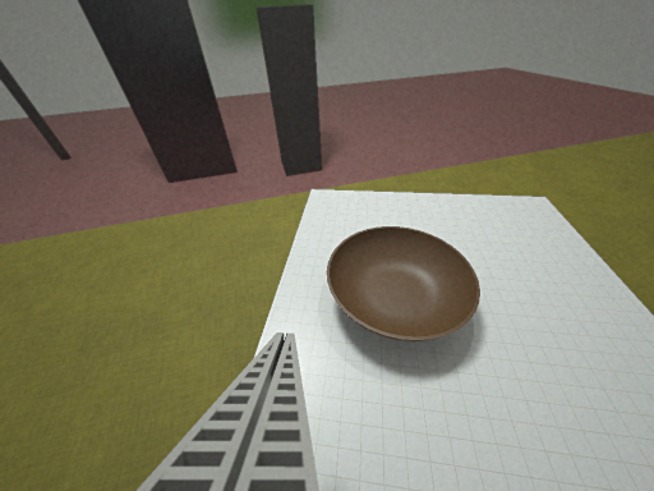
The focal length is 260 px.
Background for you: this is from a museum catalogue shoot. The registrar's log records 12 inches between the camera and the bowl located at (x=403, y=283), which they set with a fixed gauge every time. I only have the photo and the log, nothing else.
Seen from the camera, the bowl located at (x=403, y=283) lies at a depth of 12 inches.
